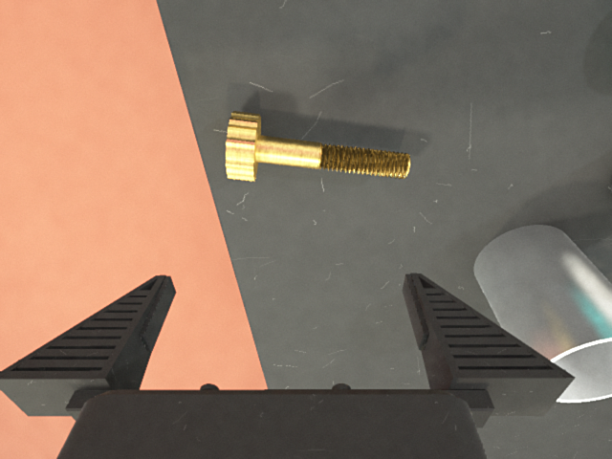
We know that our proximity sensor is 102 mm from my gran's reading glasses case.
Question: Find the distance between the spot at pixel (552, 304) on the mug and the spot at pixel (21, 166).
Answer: 1153 mm

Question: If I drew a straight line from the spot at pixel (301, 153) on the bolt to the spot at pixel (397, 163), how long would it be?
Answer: 56 mm

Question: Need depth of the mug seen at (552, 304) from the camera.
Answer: 214 mm

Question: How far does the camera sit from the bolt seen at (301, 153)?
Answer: 199 mm

